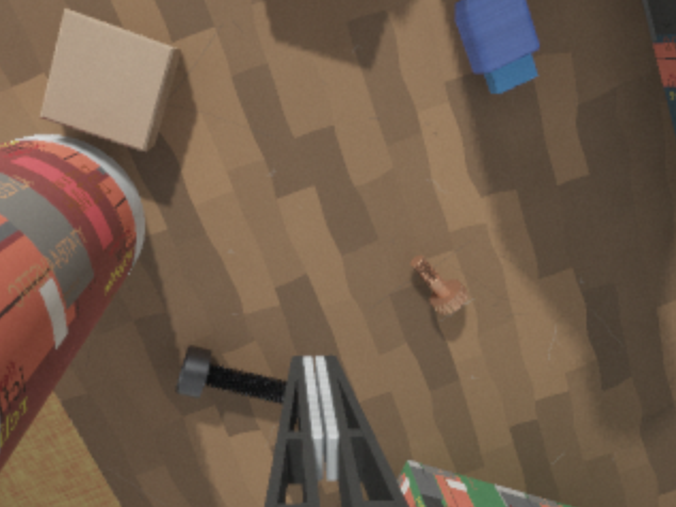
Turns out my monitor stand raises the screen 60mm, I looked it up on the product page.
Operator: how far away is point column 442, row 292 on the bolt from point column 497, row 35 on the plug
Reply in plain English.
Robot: I get 95mm.
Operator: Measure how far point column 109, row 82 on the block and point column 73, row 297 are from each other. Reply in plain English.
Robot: They're about 76mm apart.
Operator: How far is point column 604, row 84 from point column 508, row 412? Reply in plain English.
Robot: Approximately 143mm.
